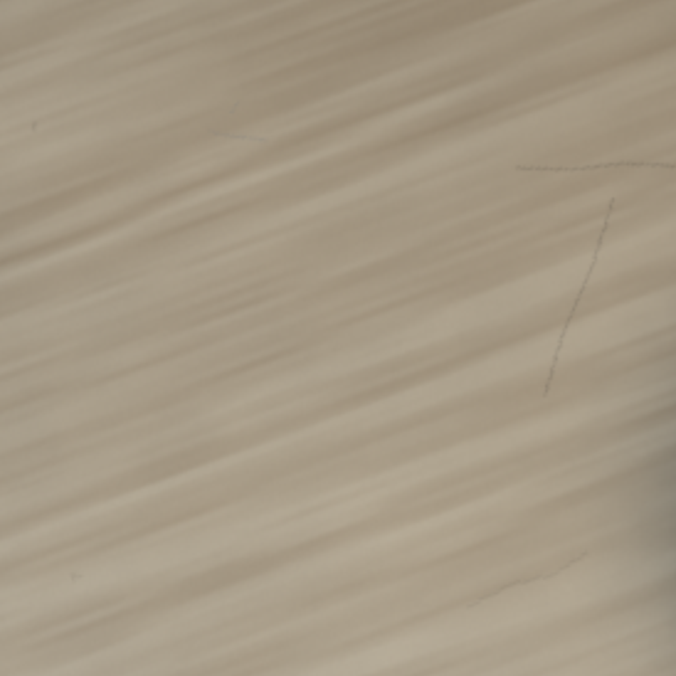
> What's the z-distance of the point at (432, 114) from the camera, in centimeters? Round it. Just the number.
25
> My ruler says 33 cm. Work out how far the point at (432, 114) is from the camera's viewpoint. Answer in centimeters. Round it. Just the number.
33
